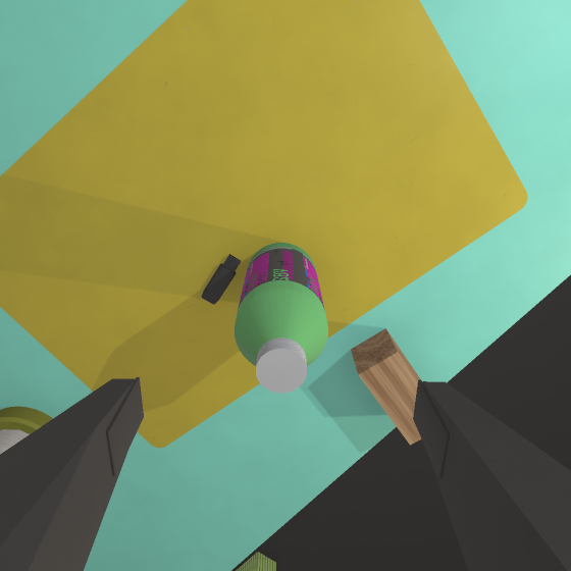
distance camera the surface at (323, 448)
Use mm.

approximately 482 millimeters

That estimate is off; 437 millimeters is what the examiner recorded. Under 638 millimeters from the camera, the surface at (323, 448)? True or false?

true

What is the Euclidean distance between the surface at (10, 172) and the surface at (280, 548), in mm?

approximately 1693 millimeters

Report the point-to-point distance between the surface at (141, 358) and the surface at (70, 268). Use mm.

approximately 98 millimeters

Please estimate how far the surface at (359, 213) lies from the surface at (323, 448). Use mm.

approximately 234 millimeters

